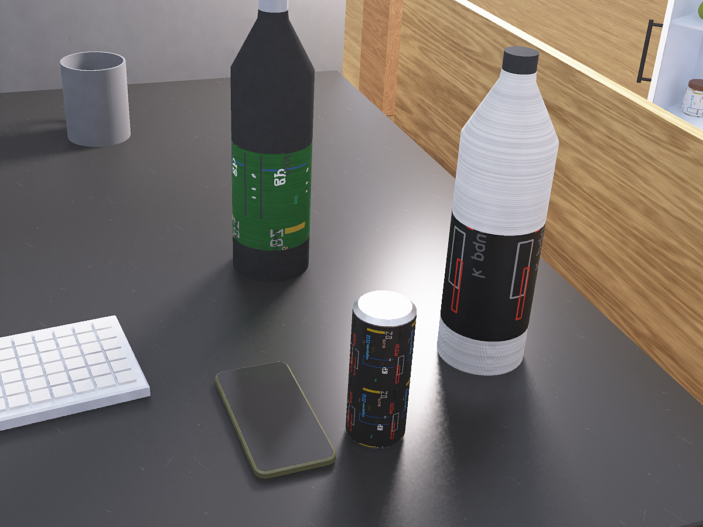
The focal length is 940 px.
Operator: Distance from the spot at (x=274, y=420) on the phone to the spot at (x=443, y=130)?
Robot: 0.928 m or so.
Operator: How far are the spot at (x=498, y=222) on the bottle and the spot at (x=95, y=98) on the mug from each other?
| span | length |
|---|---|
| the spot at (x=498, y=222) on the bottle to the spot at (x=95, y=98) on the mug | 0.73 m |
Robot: According to the information above, 0.73 m.
